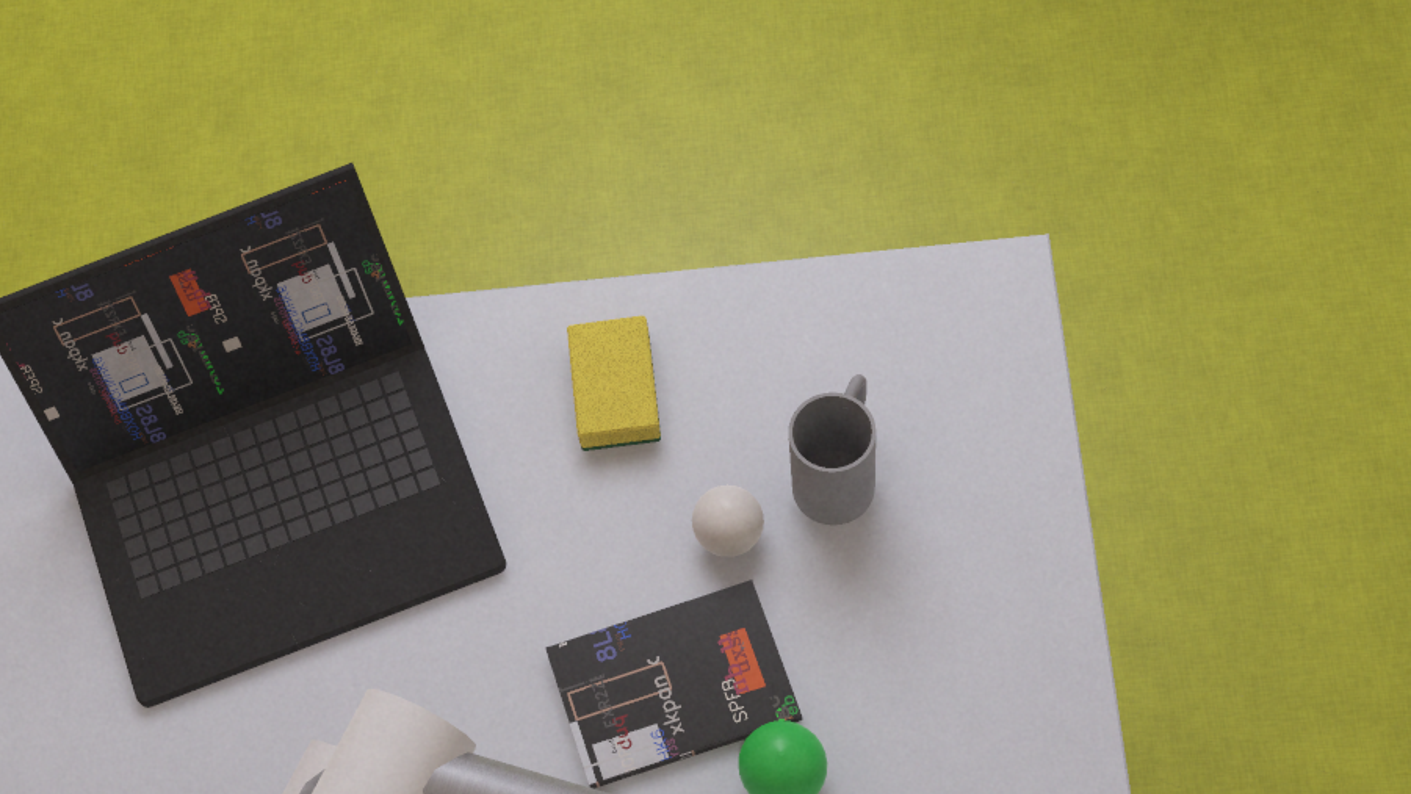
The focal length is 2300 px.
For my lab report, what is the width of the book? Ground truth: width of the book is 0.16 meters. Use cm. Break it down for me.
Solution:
True span = 16.0 cm (from the question)
Answer: 16.0 cm
